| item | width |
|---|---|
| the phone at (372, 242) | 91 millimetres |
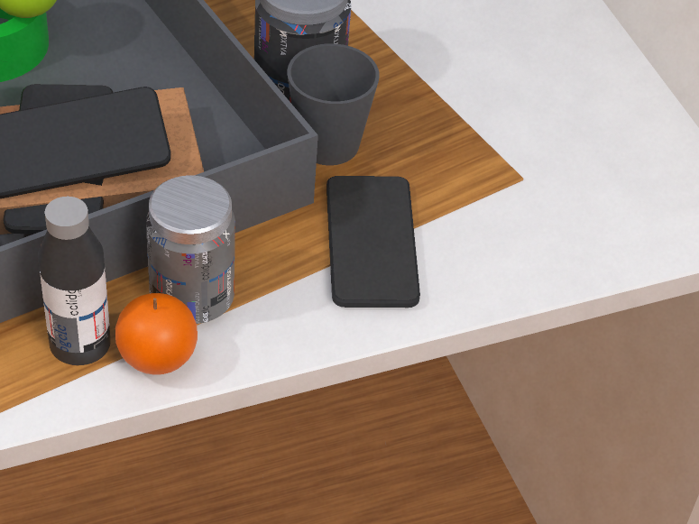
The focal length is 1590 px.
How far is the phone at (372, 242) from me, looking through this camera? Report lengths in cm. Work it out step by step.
Real size ≈ 9.1 cm (given)
Edge pixels: (329, 243), (414, 239)
Size in pixels = √((414 − 329)² + (243 − 239)²) = 85 px
Depth = focal length × real size ÷ size in pixels = 1590 × 9.1 ÷ 85 = 170.2 cm
